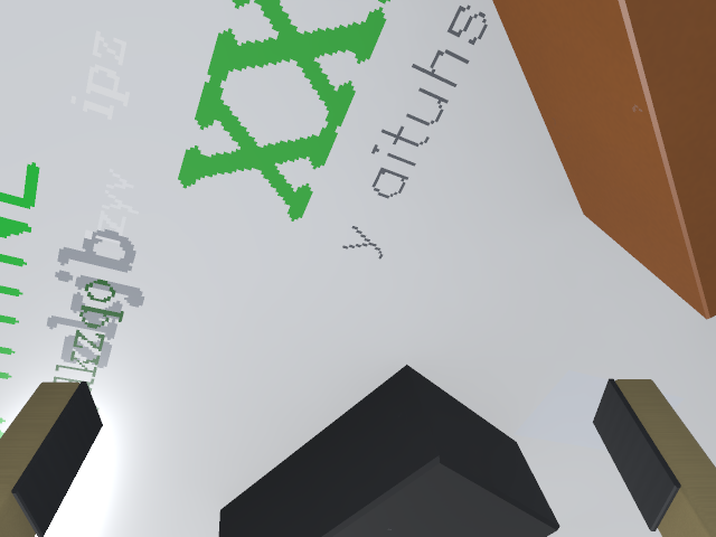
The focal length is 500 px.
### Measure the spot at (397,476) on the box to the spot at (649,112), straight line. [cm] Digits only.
7.2

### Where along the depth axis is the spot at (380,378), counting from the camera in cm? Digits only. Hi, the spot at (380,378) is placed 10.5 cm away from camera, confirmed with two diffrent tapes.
10.5

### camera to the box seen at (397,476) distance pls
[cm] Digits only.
8.9

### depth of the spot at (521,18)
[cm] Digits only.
6.1

